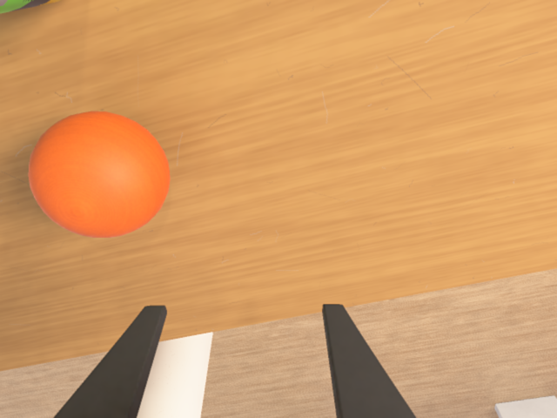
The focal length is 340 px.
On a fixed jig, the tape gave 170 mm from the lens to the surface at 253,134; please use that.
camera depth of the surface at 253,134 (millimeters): 170
